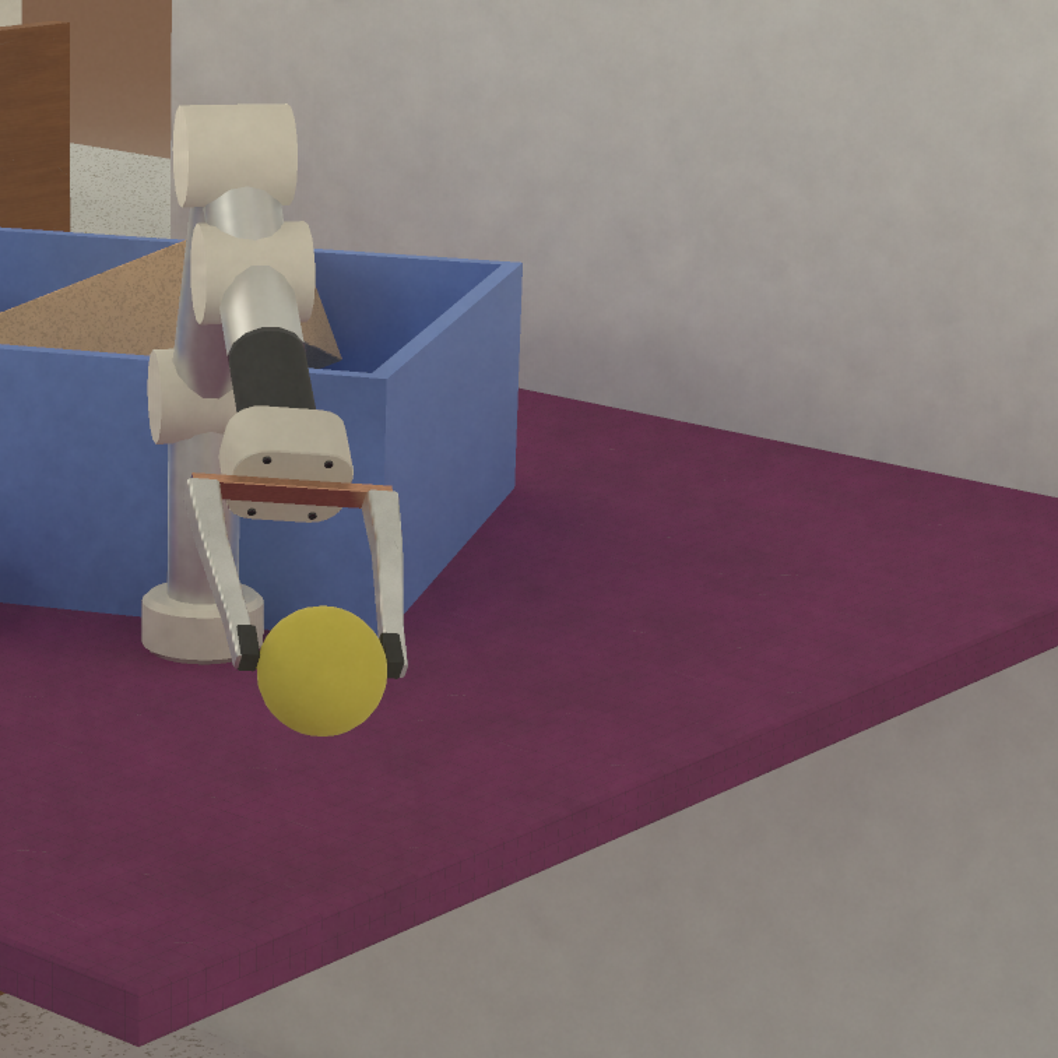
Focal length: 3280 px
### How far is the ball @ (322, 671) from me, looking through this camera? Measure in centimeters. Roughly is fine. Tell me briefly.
164 centimetres from the camera.

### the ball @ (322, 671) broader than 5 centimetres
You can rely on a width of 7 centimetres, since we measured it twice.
yes

